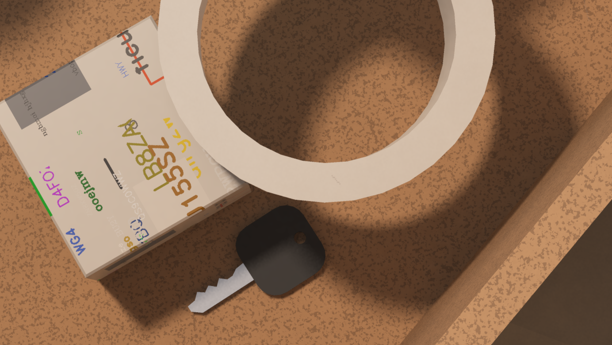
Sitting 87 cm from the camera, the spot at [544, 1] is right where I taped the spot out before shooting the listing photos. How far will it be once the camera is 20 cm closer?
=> 67 cm.
